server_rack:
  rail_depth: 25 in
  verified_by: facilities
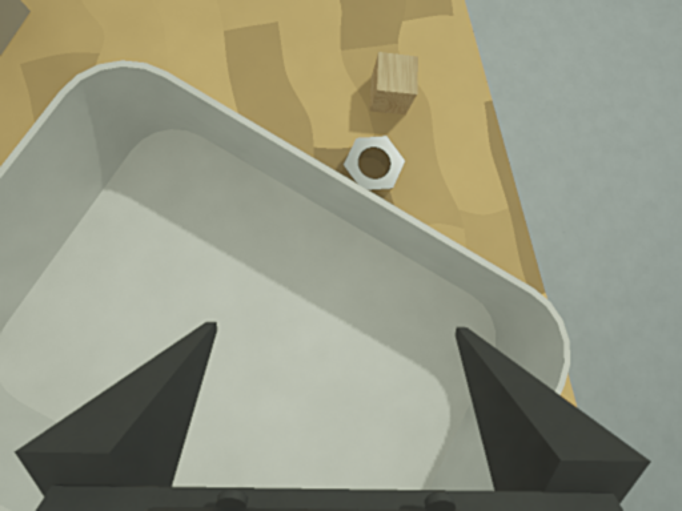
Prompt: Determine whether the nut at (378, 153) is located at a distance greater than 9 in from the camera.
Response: Yes

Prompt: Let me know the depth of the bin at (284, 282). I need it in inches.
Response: 10.2 in

